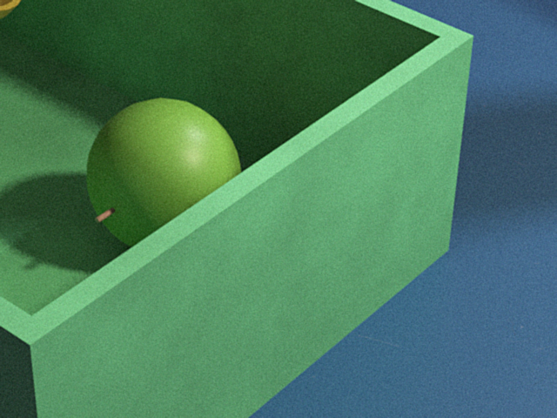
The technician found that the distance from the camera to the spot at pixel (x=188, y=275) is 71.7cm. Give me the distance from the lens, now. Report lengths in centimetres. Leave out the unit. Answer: 71.7
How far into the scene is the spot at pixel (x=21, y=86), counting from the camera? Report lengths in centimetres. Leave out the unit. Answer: 106.7
